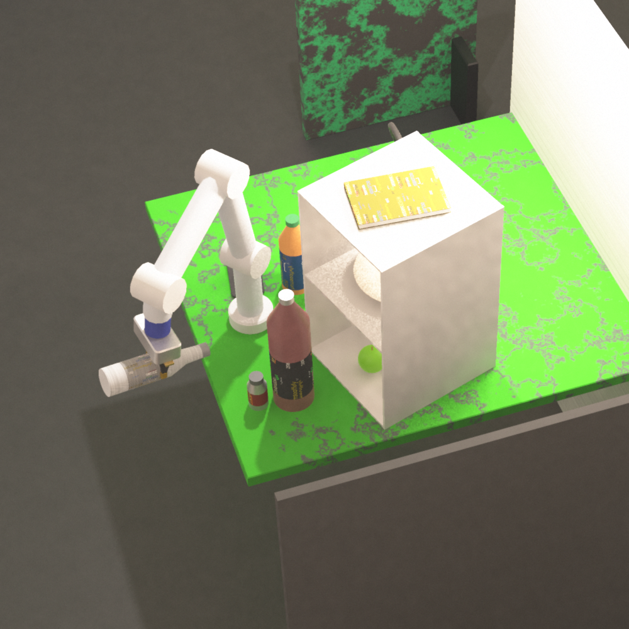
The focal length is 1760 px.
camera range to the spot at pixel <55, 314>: 4.85m.
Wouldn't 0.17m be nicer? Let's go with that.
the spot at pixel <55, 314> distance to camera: 4.85m.
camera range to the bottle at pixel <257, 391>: 3.66m.
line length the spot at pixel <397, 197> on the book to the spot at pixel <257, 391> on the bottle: 0.53m.
